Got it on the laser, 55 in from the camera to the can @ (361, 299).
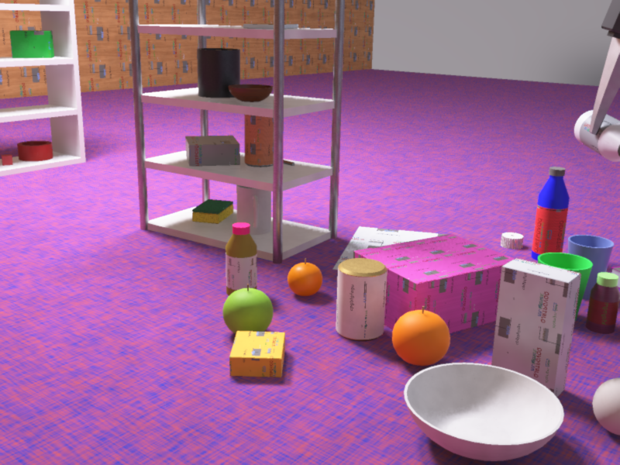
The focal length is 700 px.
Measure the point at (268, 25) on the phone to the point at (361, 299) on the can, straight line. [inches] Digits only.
31.1
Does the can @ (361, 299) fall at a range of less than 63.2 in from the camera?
yep
